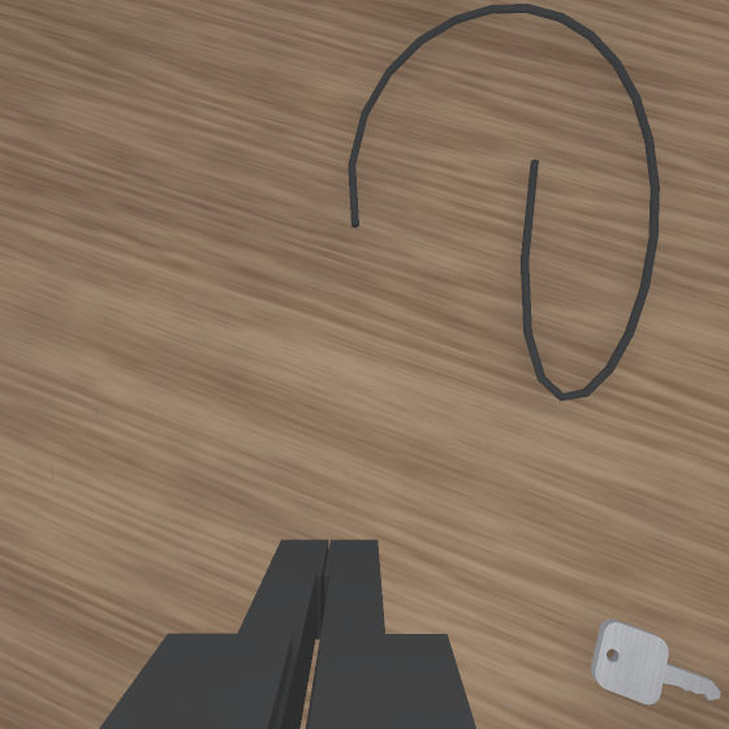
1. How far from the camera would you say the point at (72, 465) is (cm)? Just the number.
17.9
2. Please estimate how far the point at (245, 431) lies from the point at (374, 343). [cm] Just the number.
6.1
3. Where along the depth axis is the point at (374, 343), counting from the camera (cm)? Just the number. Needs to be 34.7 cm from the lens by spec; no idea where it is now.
18.2
